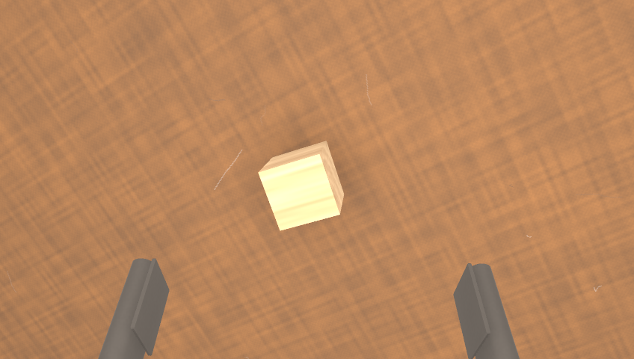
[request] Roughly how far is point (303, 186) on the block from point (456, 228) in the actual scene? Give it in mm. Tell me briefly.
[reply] About 96 mm, straight-line.
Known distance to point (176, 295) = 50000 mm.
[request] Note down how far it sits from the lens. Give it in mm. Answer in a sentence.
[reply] That 50000 mm doesn't fit this picture. I'd estimate 288 mm.
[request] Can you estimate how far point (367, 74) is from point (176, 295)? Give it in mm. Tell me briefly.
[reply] 187 mm or so.
